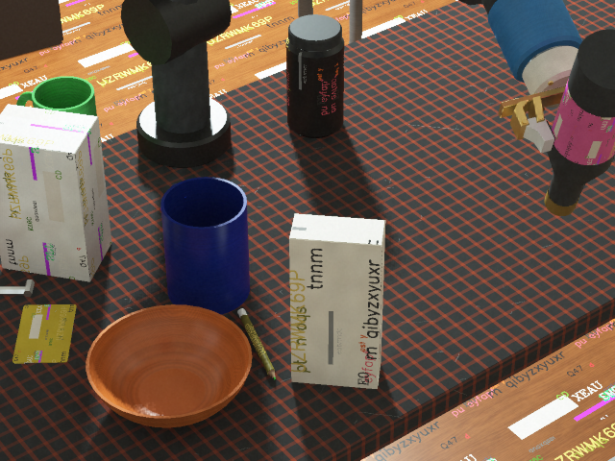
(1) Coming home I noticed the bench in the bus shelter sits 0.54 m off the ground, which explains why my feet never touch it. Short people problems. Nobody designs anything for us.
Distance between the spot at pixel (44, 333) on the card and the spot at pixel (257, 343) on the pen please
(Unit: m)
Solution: I'd say 0.21 m.
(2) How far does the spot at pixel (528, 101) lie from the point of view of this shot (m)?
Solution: 1.34 m from the camera.
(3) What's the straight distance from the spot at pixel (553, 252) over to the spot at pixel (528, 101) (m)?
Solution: I get 0.32 m.
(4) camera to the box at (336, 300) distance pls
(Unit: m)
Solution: About 1.4 m.
